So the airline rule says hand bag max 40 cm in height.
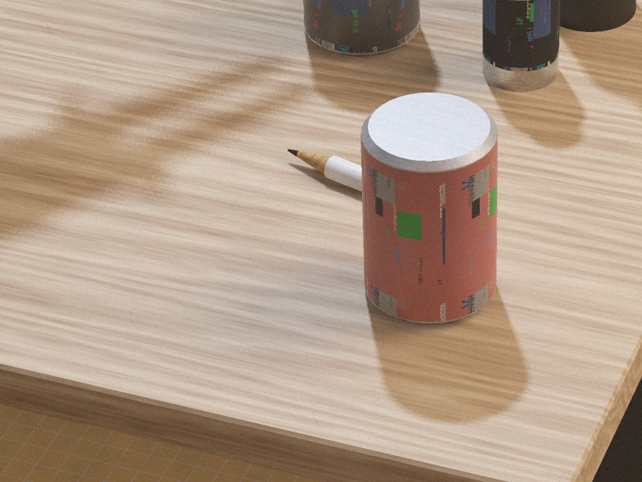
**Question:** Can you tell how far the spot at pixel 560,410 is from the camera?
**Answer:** 151 cm.

